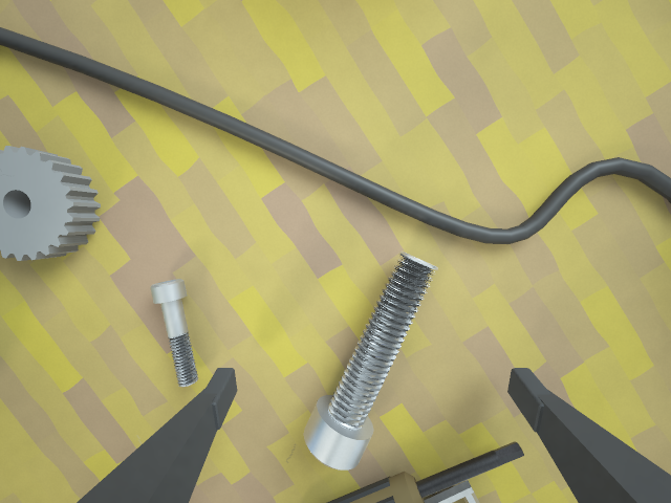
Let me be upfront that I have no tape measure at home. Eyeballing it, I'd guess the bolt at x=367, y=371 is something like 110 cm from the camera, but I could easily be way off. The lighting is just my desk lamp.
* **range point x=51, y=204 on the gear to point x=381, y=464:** 17.1 cm
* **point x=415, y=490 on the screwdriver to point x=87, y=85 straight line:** 21.1 cm
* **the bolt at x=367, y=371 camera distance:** 11.9 cm
